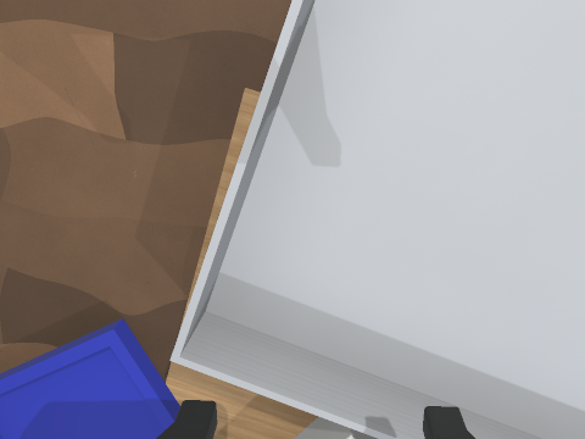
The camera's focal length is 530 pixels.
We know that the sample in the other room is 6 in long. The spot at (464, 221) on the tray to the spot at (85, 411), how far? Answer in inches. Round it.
8 in
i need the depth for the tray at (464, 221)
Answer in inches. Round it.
8 in
